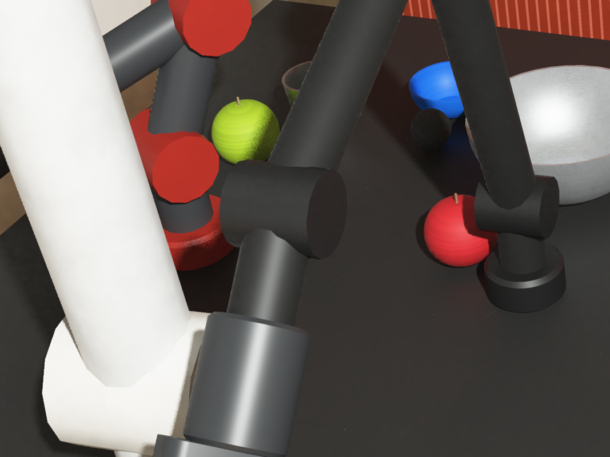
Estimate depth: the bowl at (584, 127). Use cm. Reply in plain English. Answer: The camera sees the bowl at (584, 127) at a depth of 149.4 centimeters.
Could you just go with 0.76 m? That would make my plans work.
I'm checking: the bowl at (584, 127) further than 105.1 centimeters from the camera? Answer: yes
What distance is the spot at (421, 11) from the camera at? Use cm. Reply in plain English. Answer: The camera depth at the spot at (421, 11) is 201.5 centimeters.
